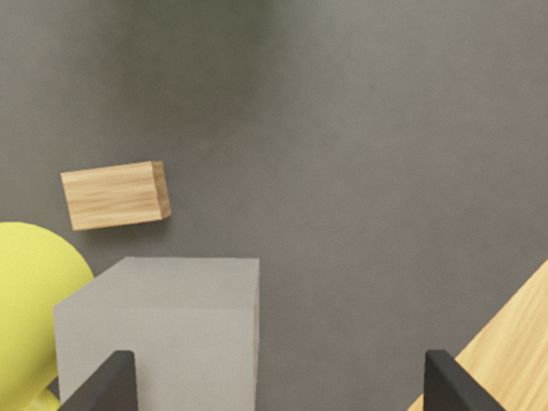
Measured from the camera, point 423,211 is 0.161 meters away.
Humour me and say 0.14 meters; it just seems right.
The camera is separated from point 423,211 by 0.161 meters.
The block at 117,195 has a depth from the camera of 0.143 meters.
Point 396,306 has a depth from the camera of 0.167 meters.
